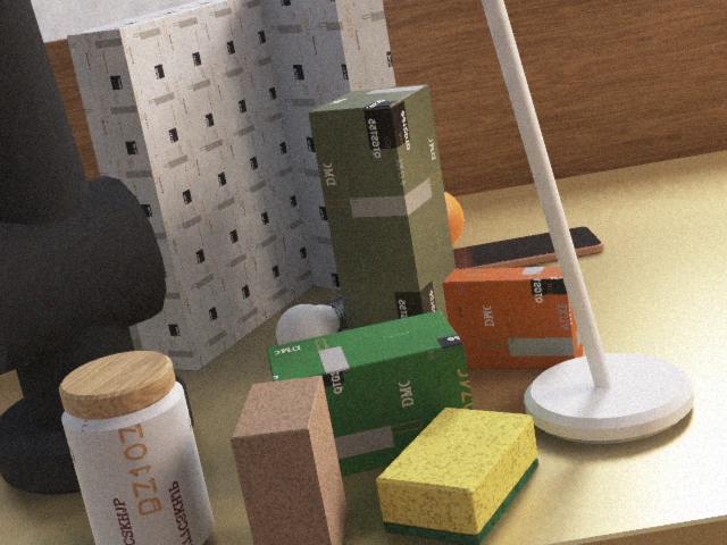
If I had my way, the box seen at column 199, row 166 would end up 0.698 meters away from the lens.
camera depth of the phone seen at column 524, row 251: 1.081 meters
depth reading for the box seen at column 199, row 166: 0.95 meters
